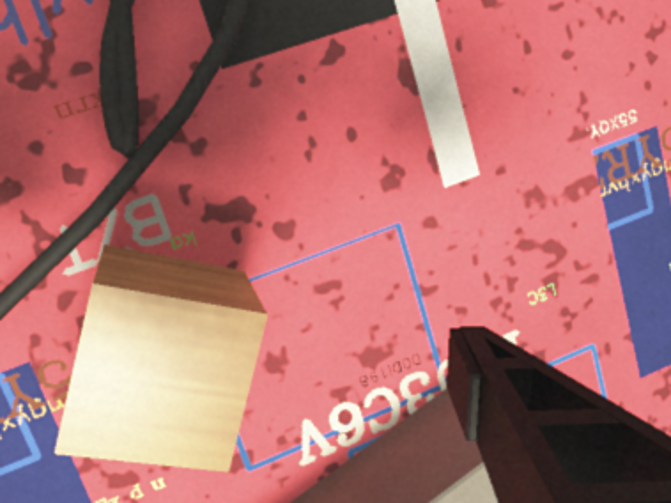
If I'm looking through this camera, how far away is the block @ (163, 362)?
15.7 cm
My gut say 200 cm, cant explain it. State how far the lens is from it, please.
15.7 cm
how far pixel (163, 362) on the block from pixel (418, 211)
9.3 cm
